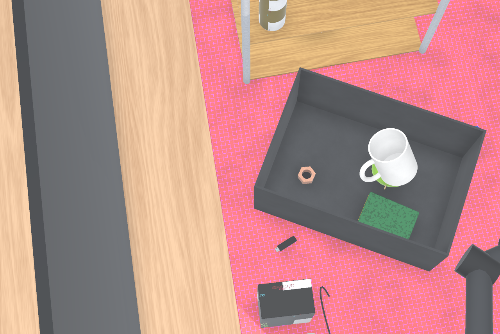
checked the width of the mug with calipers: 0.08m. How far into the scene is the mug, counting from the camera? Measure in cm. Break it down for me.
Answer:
Physical size ≈ 8.0 cm (your figure)
Edges: (369, 153), (415, 160)
Size in the image = √((415 - 369)² + (160 - 153)²) = 47 px
Focal length ≈ 820 px
Distance = focal length × physical size / size in the image = 820 × 8.0 / 47 = 139.6 cm
